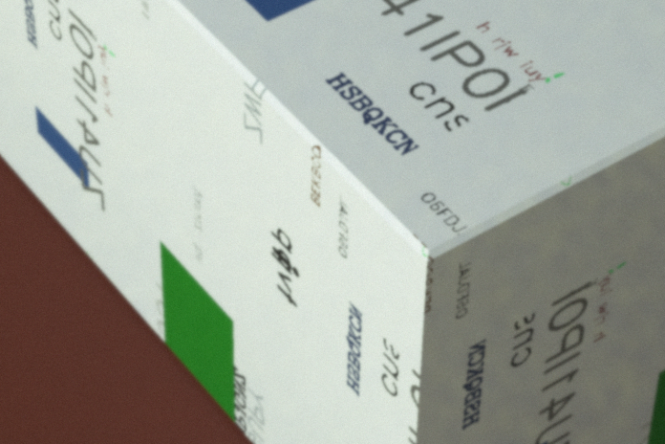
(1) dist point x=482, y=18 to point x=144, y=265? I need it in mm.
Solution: 78 millimetres
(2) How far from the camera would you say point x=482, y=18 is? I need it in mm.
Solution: 327 millimetres
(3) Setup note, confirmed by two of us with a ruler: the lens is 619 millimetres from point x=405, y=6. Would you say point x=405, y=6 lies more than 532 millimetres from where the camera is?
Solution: yes
